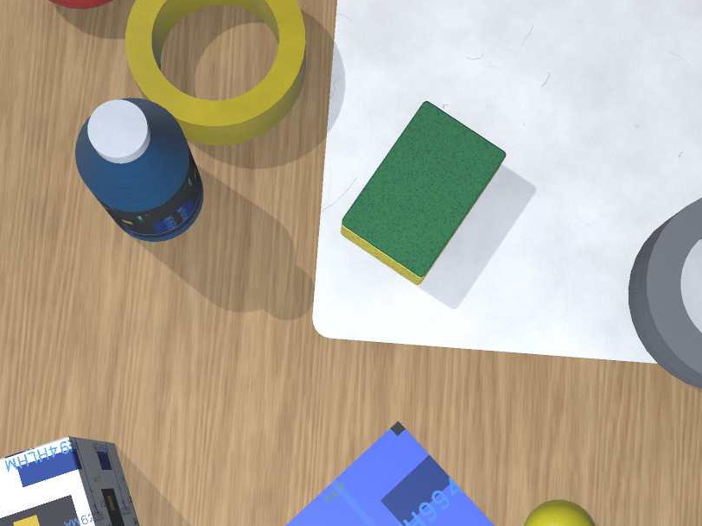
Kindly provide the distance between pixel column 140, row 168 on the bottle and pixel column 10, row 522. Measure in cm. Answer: 19 centimeters
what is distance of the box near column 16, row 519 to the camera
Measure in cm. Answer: 67 centimeters
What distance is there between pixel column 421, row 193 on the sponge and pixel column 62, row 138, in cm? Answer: 23 centimeters
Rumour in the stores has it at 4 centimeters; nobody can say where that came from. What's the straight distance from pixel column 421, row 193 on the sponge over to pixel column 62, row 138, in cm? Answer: 23 centimeters
